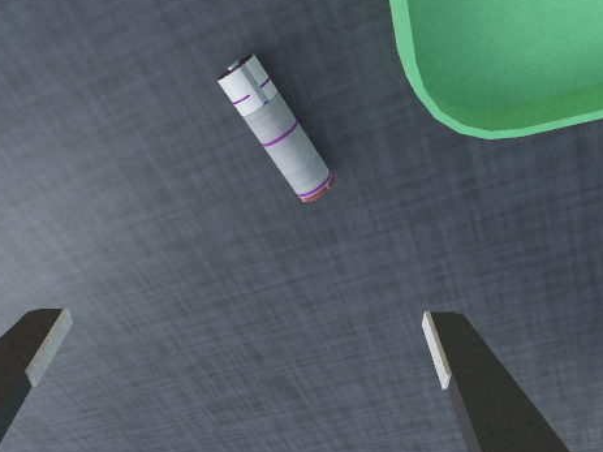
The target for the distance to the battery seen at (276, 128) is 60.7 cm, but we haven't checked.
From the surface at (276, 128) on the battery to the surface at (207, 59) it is 4.2 cm.
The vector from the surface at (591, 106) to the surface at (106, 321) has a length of 27.1 cm.
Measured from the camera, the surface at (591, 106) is 17.3 cm away.
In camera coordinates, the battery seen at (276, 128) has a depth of 19 cm.
